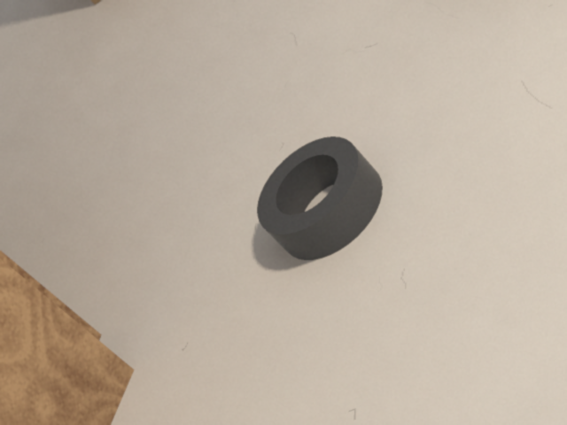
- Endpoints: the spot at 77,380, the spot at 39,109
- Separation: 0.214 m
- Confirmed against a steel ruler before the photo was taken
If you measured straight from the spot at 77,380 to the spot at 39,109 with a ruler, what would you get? 0.214 m
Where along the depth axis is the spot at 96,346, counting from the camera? 0.458 m
